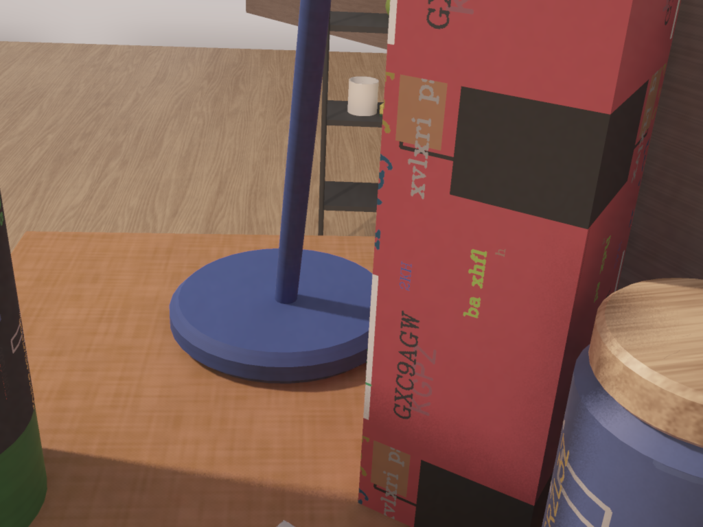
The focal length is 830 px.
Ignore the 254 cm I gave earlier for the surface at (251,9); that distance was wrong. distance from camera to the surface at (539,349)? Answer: 26 cm
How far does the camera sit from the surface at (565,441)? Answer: 23.5 cm
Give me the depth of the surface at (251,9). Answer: 543.9 cm
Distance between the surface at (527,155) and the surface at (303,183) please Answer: 15.9 cm
